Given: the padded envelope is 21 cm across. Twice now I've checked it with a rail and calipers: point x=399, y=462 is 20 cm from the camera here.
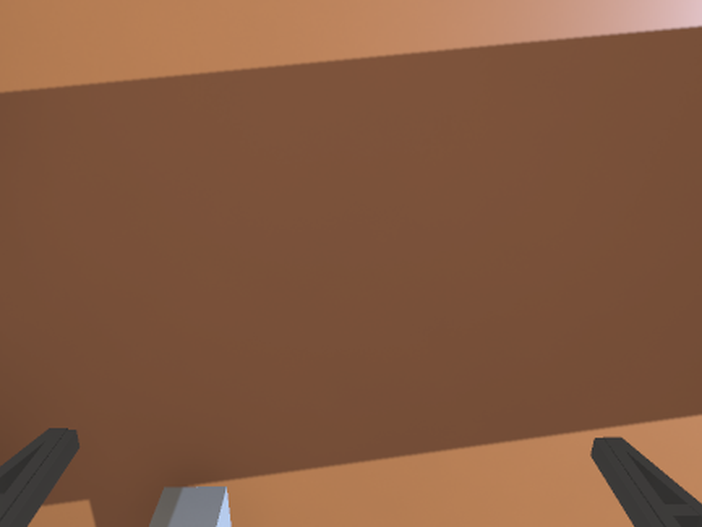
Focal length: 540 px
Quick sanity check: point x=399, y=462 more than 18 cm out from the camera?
yes
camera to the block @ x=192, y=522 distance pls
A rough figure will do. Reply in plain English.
Depth: 19 cm.
